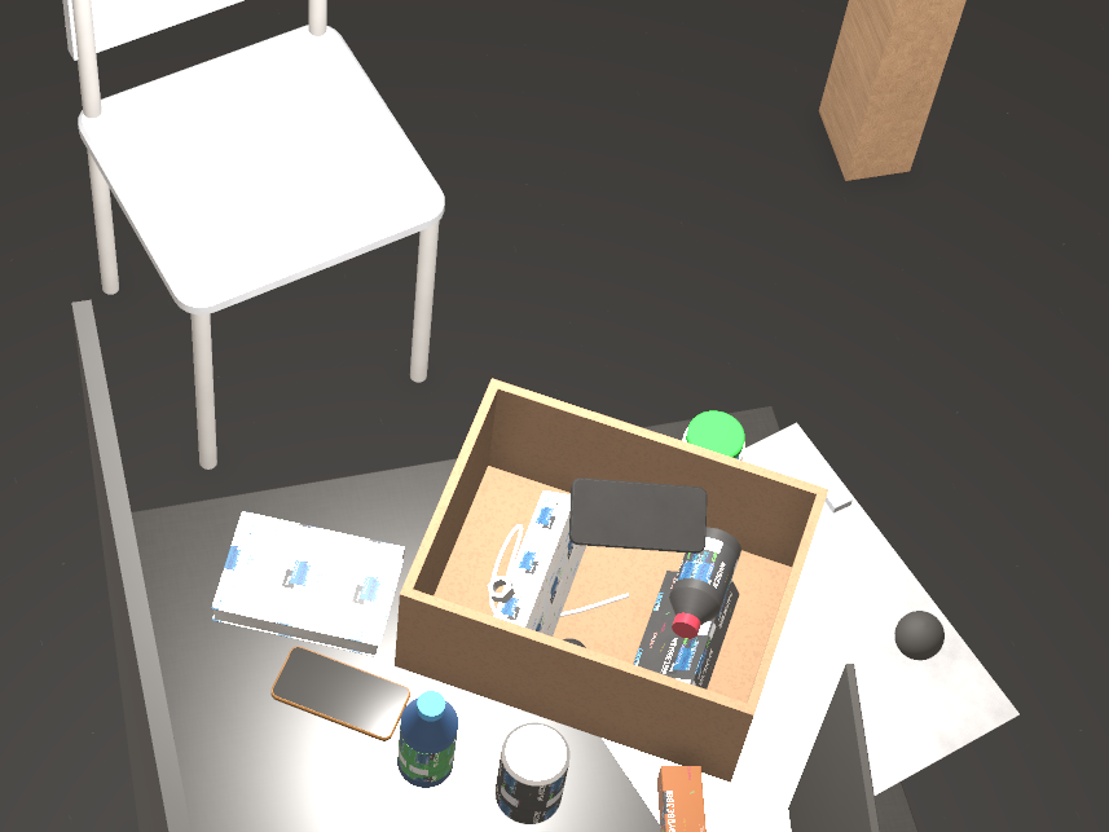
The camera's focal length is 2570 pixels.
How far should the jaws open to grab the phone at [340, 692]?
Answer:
Somewhere near 7 centimeters.
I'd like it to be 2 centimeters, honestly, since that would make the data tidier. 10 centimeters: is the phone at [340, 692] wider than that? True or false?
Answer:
False.
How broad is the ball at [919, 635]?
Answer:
I'd estimate 6 centimeters.
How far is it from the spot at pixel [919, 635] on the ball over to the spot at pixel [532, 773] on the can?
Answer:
Close to 50 centimeters.
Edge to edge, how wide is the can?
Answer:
I'd estimate 7 centimeters.
